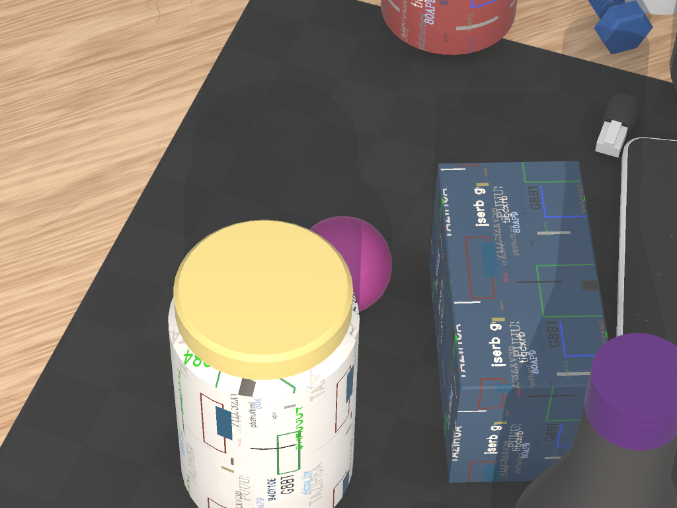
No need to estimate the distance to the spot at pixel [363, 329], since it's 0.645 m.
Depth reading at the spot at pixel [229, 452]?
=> 0.553 m
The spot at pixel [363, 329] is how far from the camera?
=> 0.645 m
